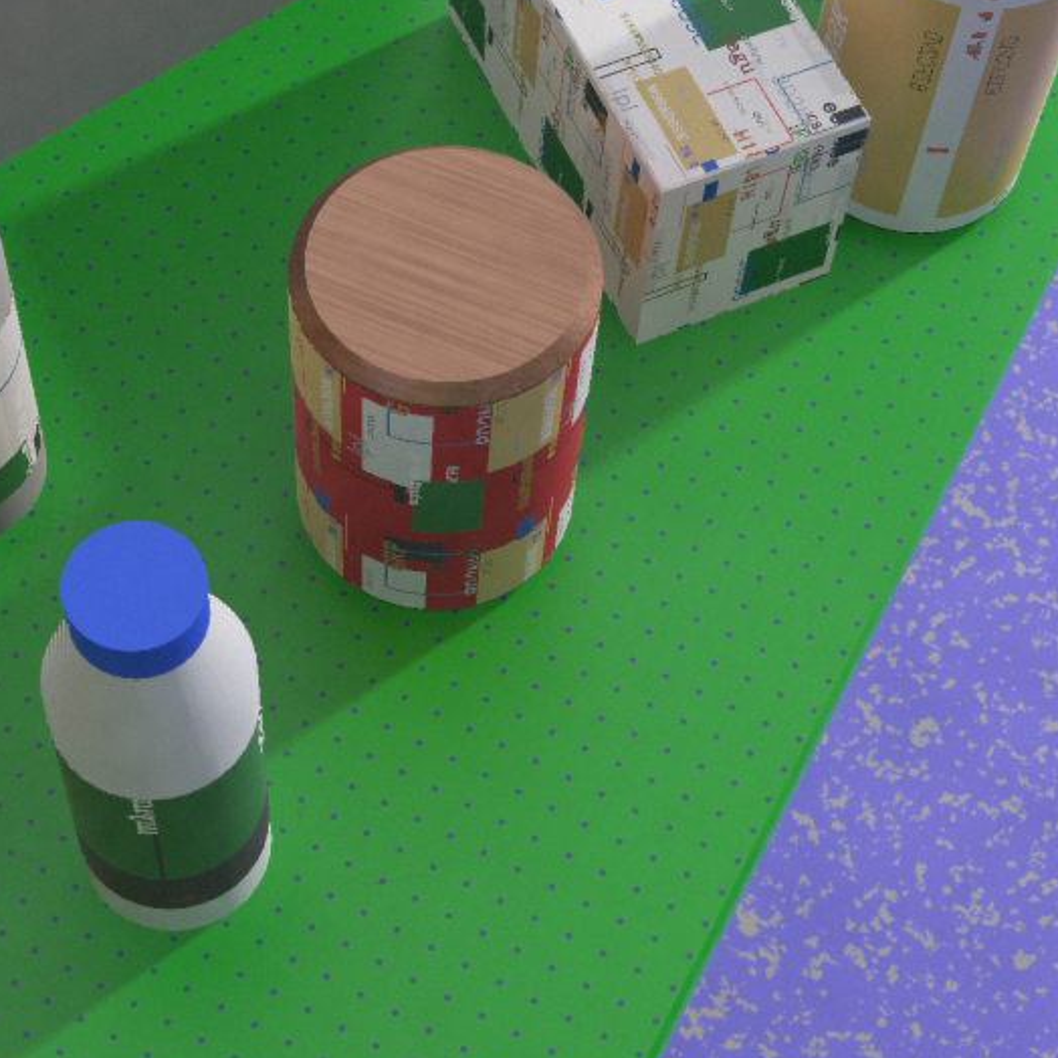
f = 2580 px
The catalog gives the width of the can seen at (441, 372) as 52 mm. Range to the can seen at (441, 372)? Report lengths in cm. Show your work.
Actual span ≈ 5.2 cm (as stated)
Edge pixels: (293, 378), (588, 378)
Span in pixels = 588 − 293 = 295 px
Distance = focal length × actual span / span in pixels = 2580 × 5.2 / 295 = 45.5 cm
